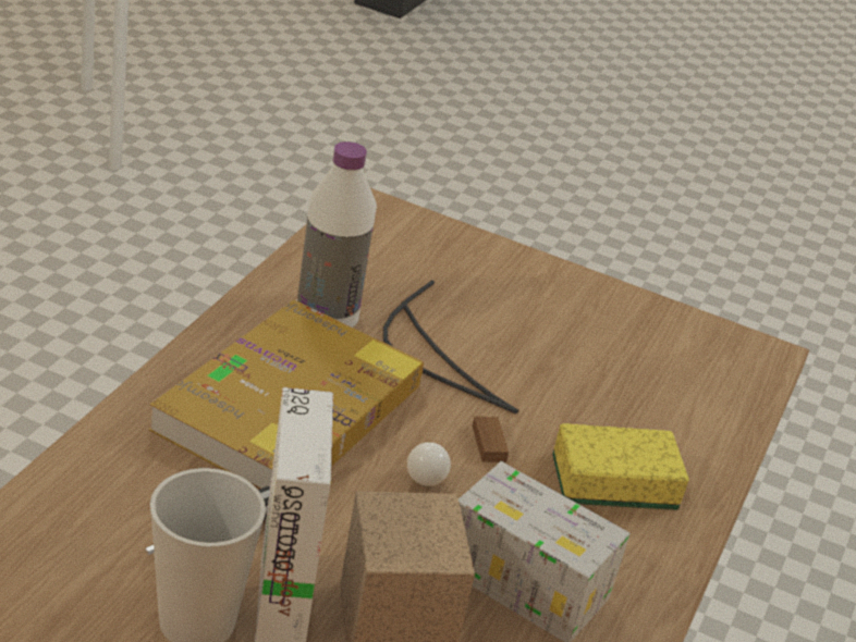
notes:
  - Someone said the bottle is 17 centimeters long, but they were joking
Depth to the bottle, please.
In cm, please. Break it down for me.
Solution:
True size: about 16.9 cm
Opposite edges: (325, 315), (352, 142)
Apparent size = sqrt((352 - 325)^2 + (315 - 142)^2) = 175 px
Focal length: about 1470 px
Depth = focal length * true size / apparent size = 1470 * 16.9 / 175 = 142.0 cm
